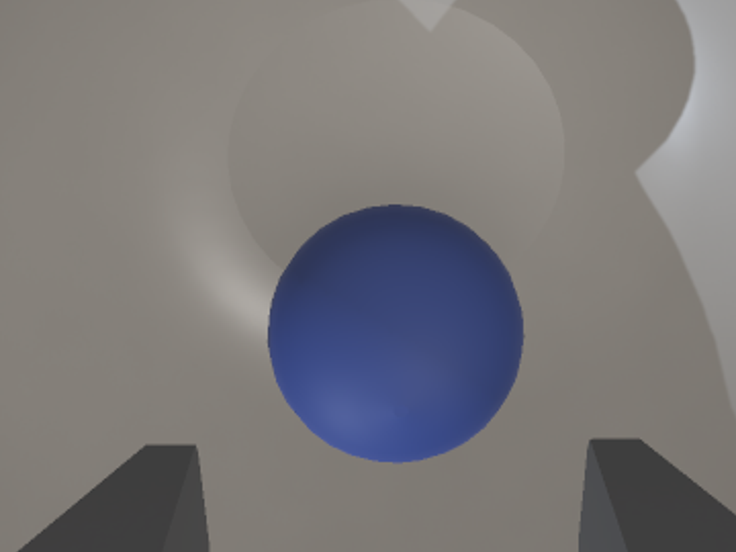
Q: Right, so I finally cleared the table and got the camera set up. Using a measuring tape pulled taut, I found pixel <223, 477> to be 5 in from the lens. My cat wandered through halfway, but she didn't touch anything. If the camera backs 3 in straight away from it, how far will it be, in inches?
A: 8 in
